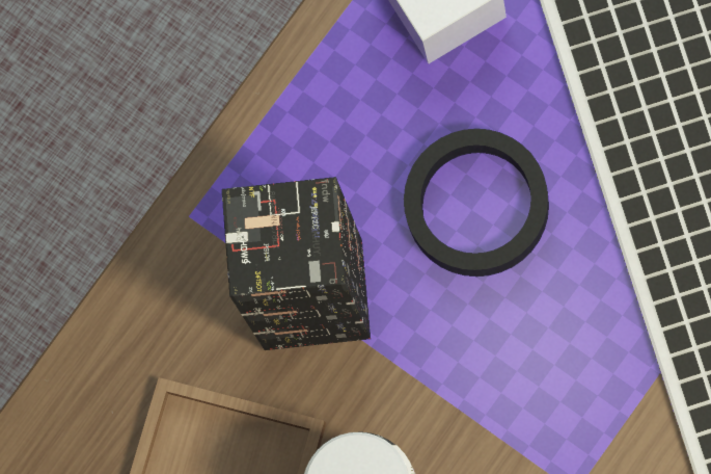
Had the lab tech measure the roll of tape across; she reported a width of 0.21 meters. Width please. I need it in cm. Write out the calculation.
Actual span = 21.0 cm (your figure)
No estimate is needed, so the answer is 21.0 cm.
